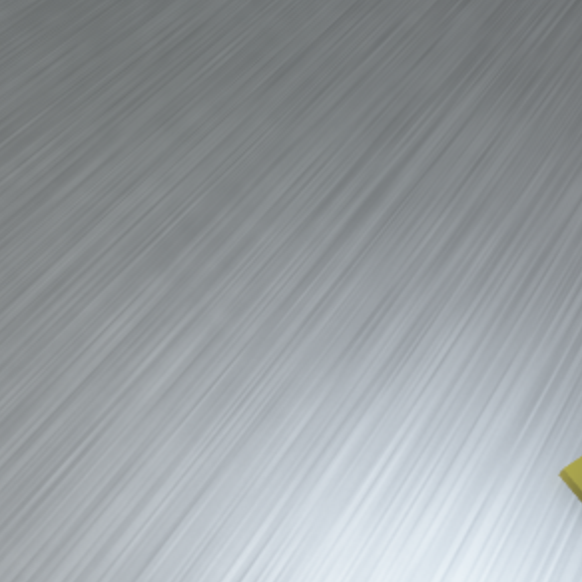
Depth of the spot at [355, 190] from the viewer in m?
Around 0.185m.
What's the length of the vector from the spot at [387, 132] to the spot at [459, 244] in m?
Around 0.05m.
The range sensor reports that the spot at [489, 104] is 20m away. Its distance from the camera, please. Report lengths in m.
20m can't be right. It looks like about 0.202m.
